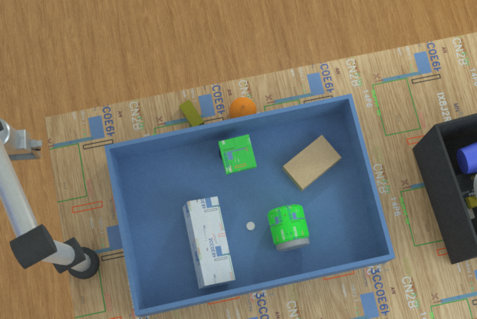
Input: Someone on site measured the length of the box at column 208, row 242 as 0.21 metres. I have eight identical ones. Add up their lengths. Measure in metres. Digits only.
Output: 1.68
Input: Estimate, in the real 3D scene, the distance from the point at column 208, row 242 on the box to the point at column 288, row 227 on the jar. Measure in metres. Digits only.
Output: 0.2
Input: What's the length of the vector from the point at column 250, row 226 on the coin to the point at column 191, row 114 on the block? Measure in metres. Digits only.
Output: 0.32
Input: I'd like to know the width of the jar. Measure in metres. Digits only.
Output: 0.09
